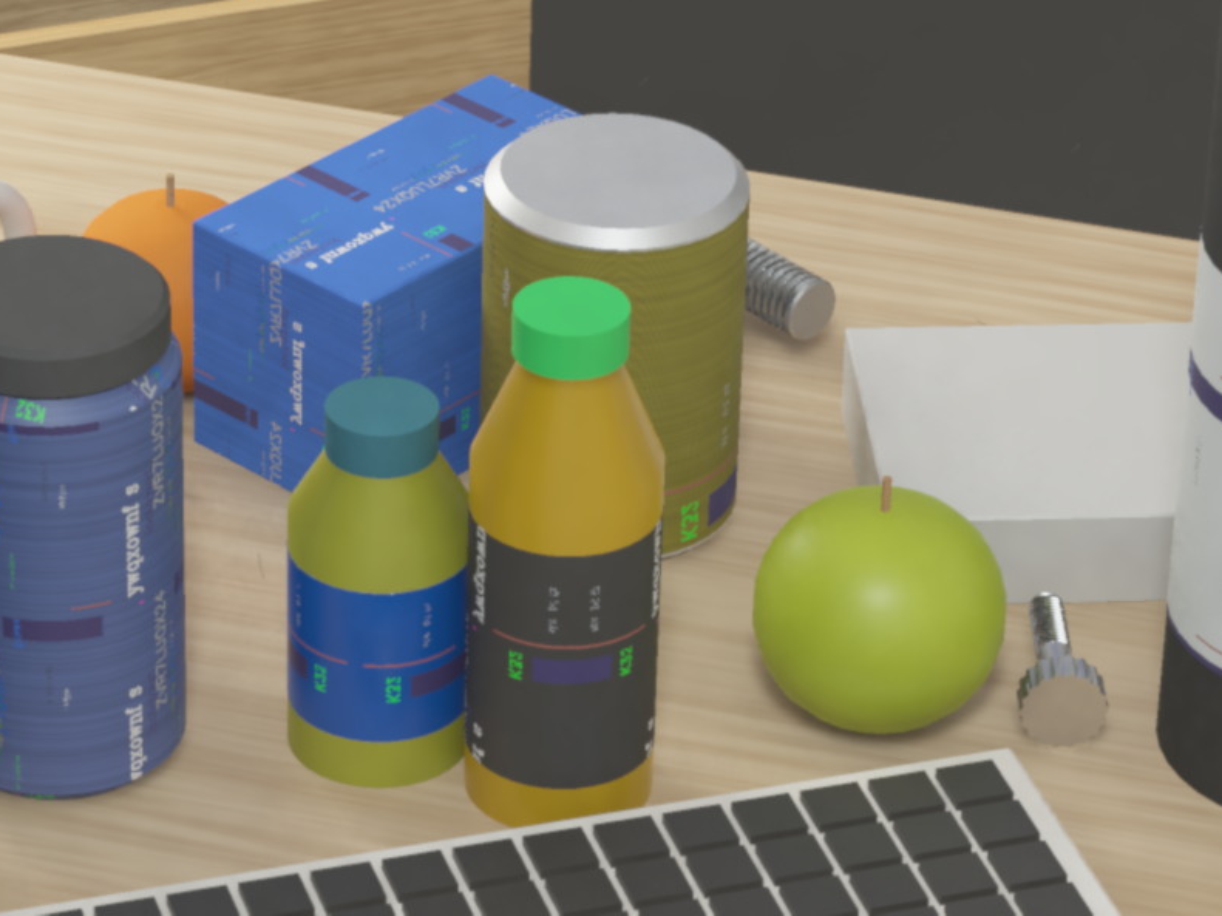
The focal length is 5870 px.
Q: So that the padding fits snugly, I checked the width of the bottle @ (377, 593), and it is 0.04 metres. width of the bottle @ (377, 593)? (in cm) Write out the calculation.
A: Real size ≈ 4.0 cm, as given
So the width is 4.0 cm.
